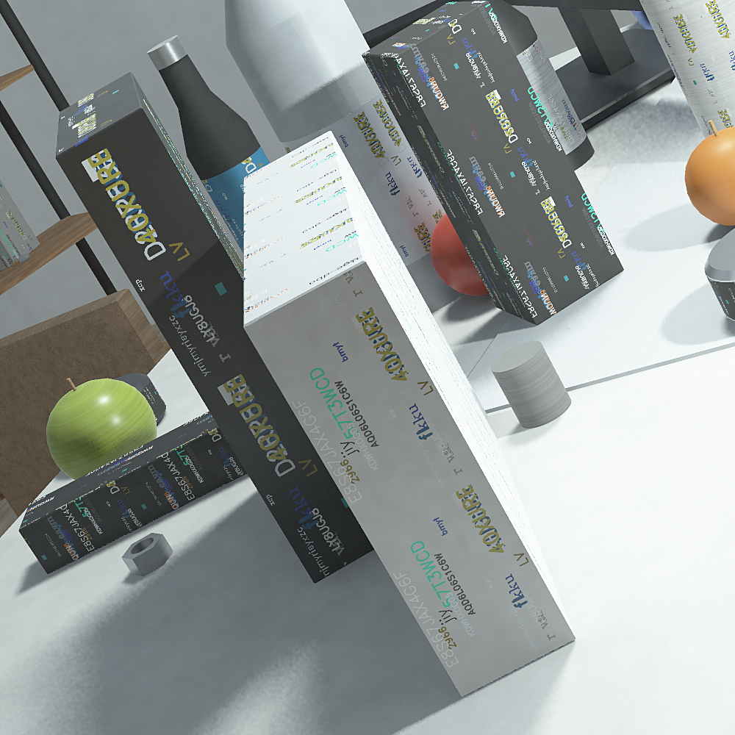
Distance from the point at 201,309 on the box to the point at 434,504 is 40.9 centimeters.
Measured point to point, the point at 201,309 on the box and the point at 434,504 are 40.9 centimeters apart.
